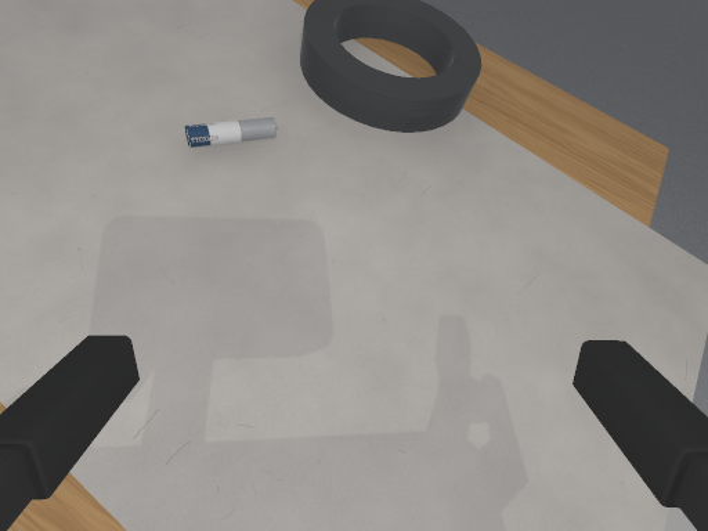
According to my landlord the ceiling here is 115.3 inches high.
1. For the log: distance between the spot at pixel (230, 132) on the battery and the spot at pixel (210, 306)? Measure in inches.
3.6
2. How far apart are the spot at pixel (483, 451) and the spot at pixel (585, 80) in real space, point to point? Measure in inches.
98.2
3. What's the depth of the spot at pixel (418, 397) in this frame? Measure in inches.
6.8
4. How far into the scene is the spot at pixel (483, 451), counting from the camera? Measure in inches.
6.5
